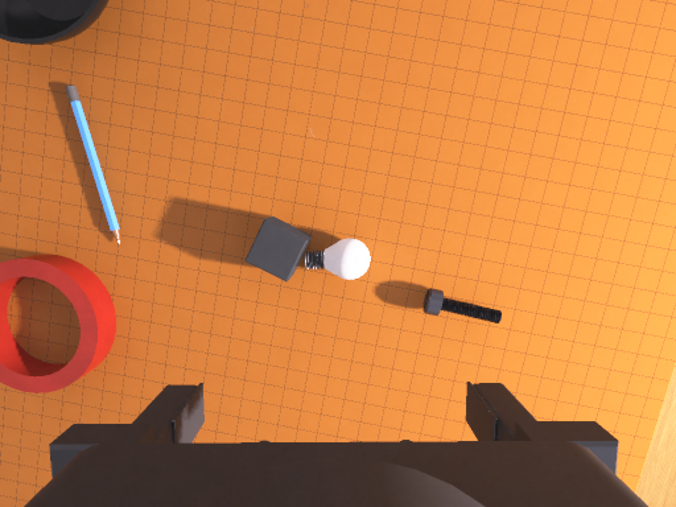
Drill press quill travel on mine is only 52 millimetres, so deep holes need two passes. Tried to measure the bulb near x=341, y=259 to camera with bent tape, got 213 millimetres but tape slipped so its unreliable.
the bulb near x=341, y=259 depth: 288 millimetres
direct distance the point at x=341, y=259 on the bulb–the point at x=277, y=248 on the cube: 43 millimetres
